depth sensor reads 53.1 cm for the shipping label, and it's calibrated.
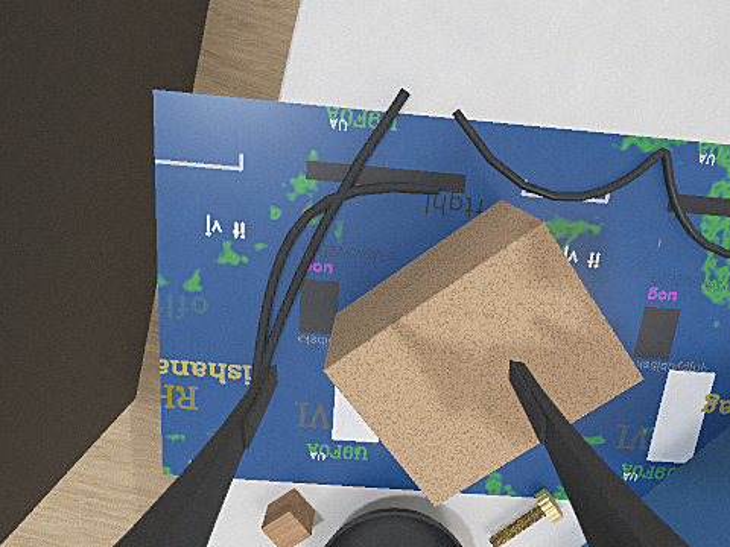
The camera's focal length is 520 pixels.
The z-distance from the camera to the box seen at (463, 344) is 27.7 cm.
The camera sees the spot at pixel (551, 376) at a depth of 28 cm.
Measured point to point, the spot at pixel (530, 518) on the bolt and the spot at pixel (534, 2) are 36.8 cm apart.
